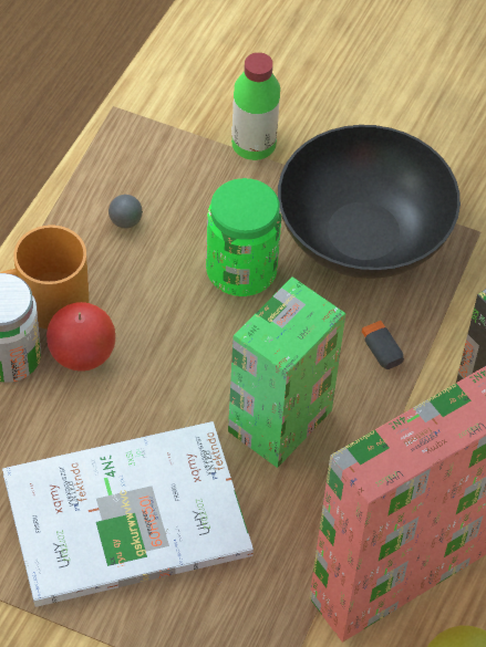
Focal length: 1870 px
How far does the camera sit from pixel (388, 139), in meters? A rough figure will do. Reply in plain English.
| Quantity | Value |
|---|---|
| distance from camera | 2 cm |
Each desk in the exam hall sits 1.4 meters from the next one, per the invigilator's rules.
2 cm can't be right. It looks like about 2 meters.
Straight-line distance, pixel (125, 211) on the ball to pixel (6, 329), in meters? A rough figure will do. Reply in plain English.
About 0.2 meters apart.
